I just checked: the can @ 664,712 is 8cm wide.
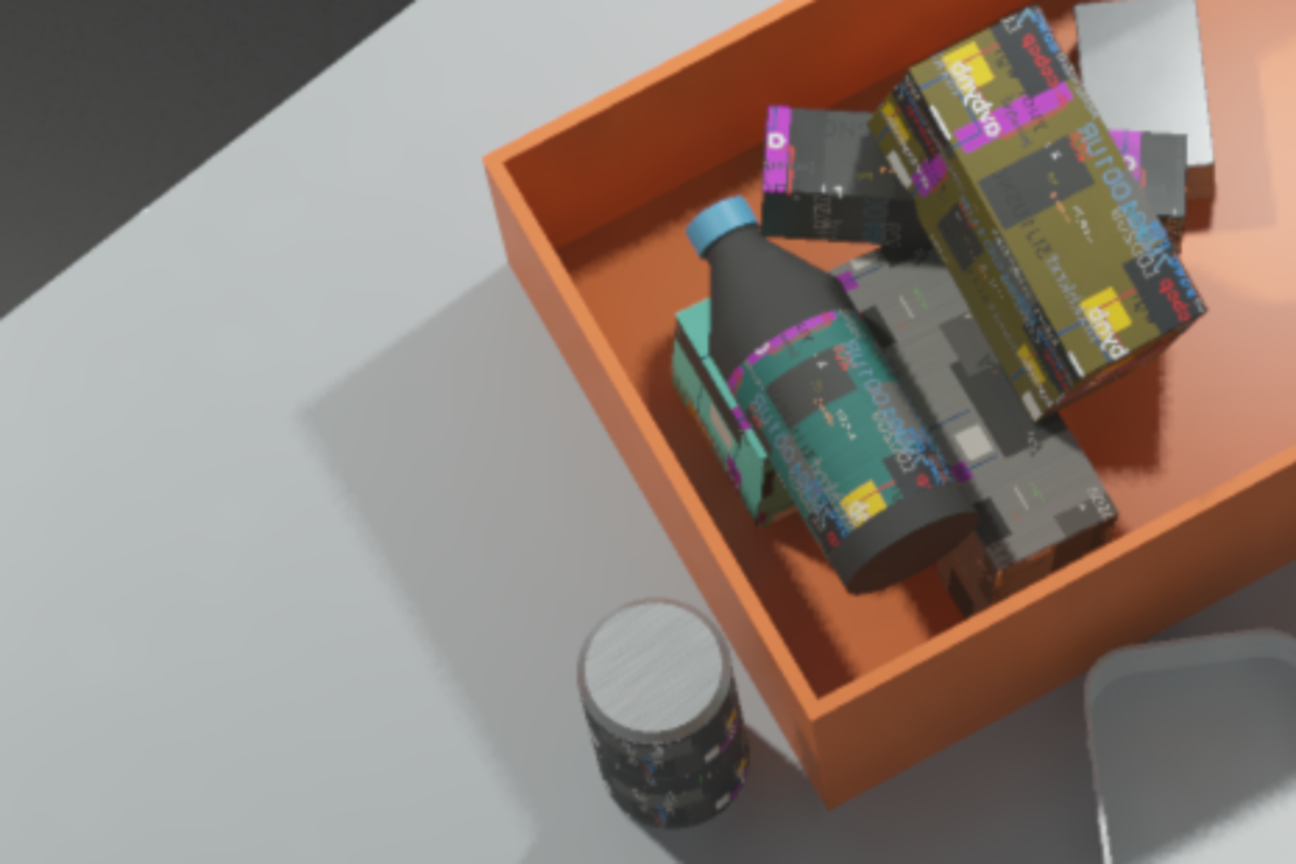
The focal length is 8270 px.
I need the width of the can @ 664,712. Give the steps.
True span ≈ 8.0 cm (given)
No estimate is needed, so the answer is 8.0 cm.
